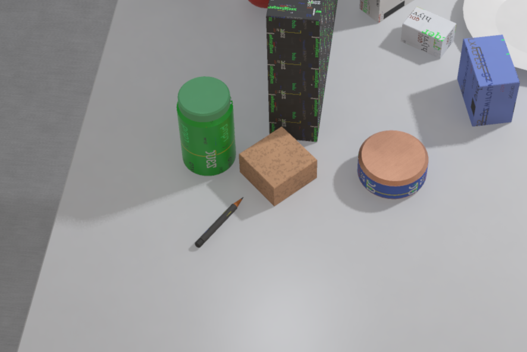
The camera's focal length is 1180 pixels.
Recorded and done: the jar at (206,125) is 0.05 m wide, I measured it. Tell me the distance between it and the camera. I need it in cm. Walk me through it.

Physical size ≈ 5.0 cm (from the question)
Edge pixels: (179, 128), (233, 124)
Apparent size = sqrt((233 - 179)^2 + (128 - 124)^2) = 54 px
Depth = focal length * physical size / apparent size = 1180 * 5.0 / 54 = 109.3 cm
